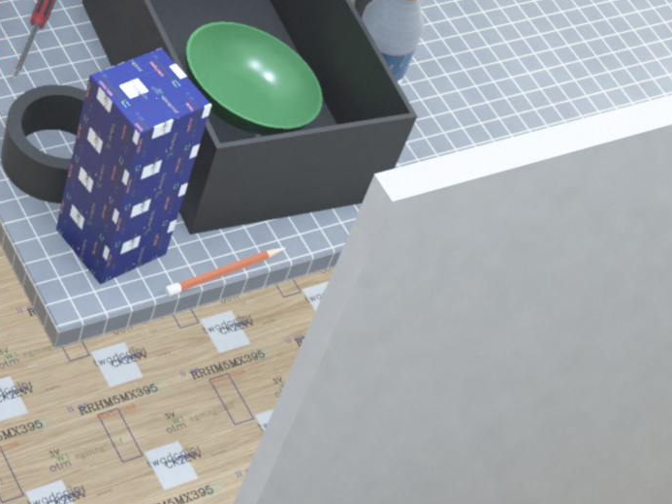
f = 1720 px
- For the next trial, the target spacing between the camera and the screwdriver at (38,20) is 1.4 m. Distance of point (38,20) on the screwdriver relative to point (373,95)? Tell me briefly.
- 0.33 m
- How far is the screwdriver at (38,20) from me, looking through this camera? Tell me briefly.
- It's roughly 1.66 m from the lens.
